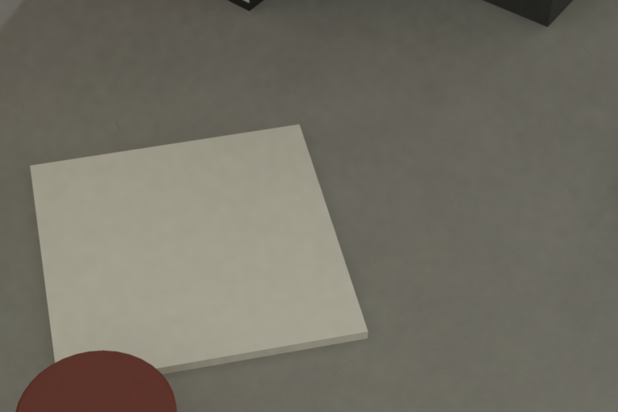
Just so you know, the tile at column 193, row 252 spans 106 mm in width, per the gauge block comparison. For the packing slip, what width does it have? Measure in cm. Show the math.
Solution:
True size = 10.6 cm (from the question)
So the width is 10.6 cm.
